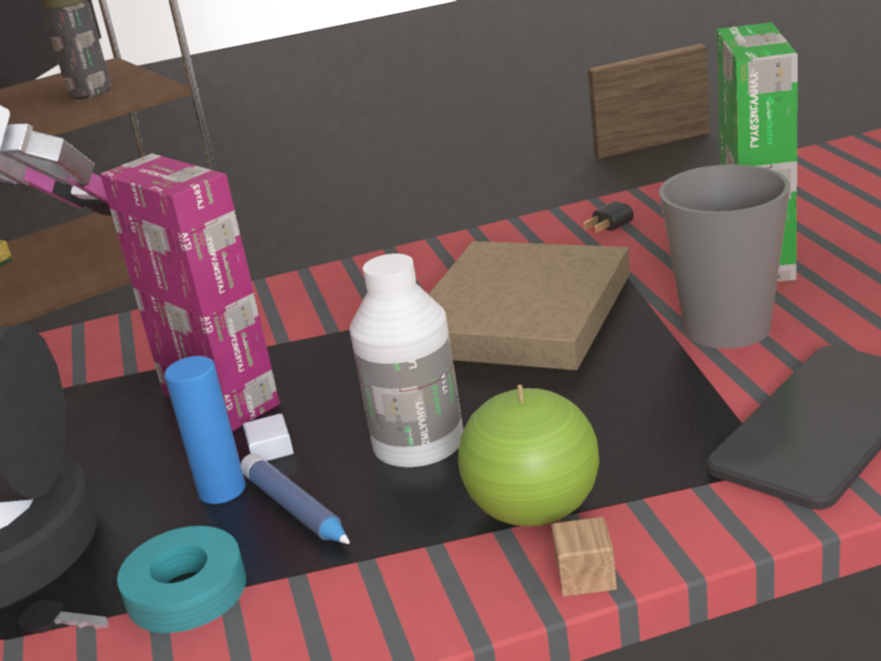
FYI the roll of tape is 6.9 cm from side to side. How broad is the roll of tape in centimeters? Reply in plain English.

According to the information above, 6.9 centimetres.

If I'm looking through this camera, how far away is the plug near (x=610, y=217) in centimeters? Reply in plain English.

The depth is 106.8 centimetres.

